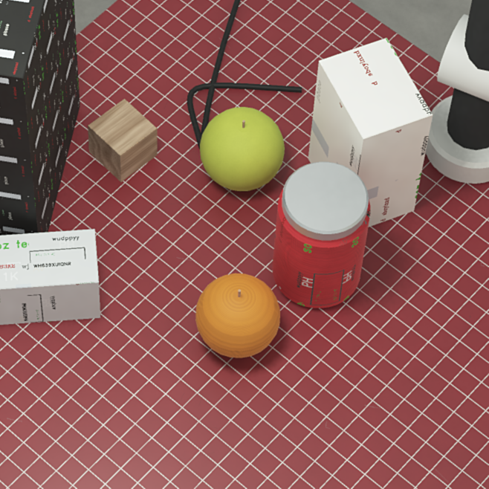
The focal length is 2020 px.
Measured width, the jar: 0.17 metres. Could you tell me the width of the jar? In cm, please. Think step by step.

Actual size ≈ 17.0 cm (your figure)
Answer: 17.0 cm
